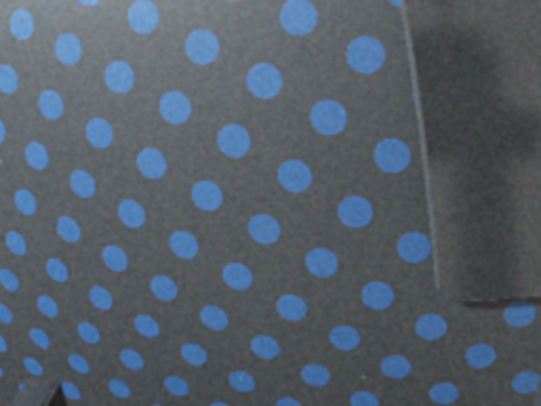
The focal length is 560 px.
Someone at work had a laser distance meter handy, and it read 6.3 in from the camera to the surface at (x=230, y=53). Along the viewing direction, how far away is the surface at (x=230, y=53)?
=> 6.3 in
